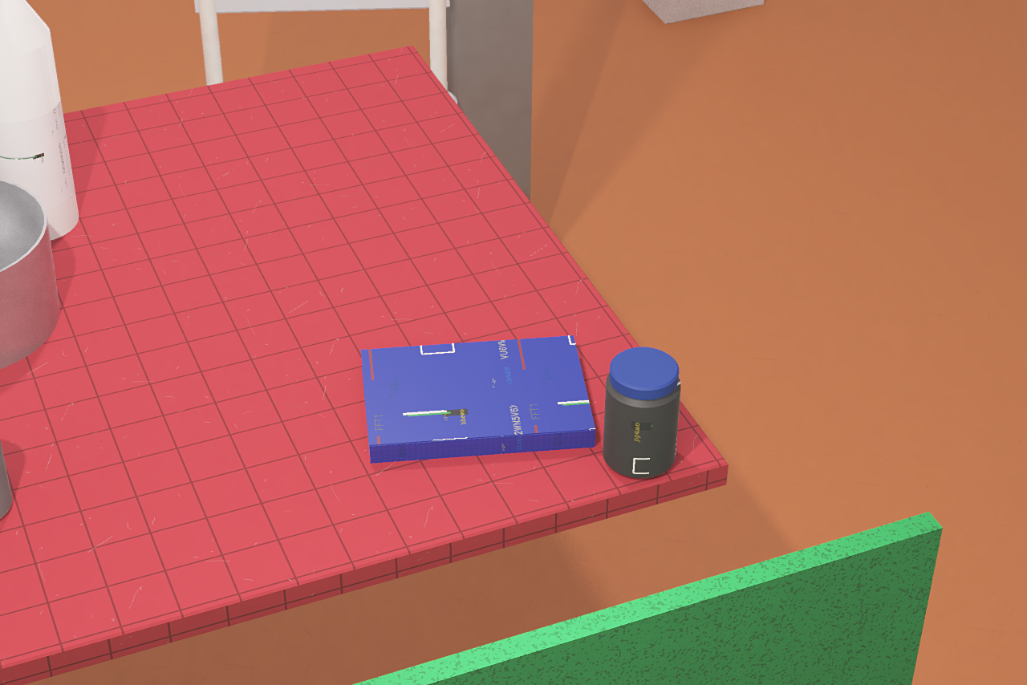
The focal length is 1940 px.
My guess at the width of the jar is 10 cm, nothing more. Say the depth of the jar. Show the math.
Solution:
Real size ≈ 6.8 cm
Edge pixels: (604, 410), (678, 414)
Apparent size = sqrt((678 - 604)^2 + (414 - 410)^2) = 74 px
Distance = focal length * real size / apparent size = 1940 * 6.8 / 74 = 178.3 cm
